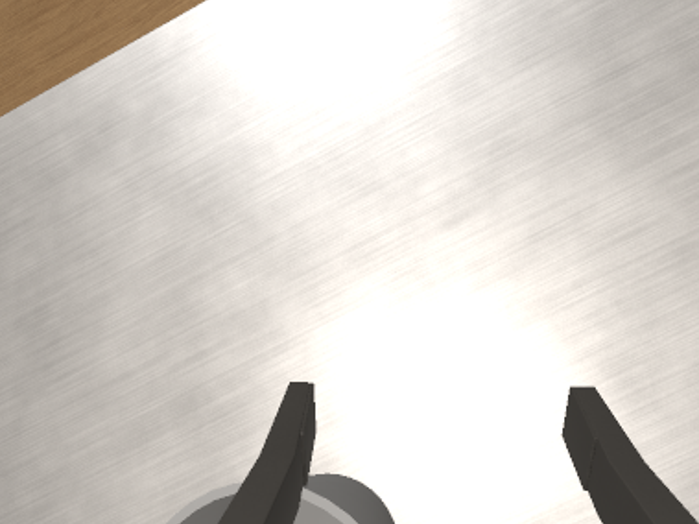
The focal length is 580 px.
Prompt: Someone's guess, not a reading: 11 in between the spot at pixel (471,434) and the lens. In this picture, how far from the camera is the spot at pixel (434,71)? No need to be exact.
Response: I'd say 11 in.

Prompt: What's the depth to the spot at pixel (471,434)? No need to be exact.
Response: The spot at pixel (471,434) sits about 10 in away.

